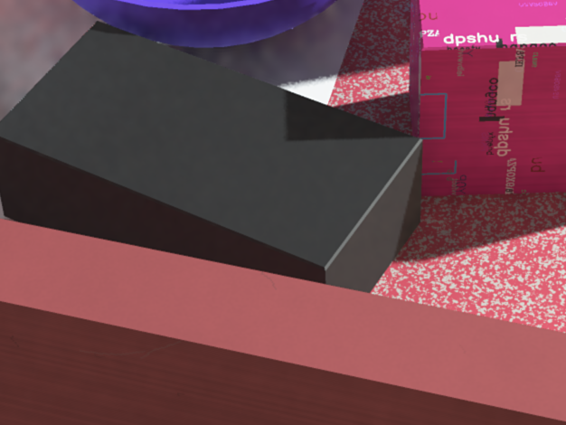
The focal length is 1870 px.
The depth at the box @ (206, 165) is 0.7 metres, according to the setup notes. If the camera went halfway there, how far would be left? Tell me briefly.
It works out to 0.35 metres.
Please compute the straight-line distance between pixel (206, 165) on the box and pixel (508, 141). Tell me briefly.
The straight-line distance between pixel (206, 165) on the box and pixel (508, 141) is 0.12 metres.
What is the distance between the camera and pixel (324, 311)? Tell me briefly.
Pixel (324, 311) sits 0.35 metres from the camera.
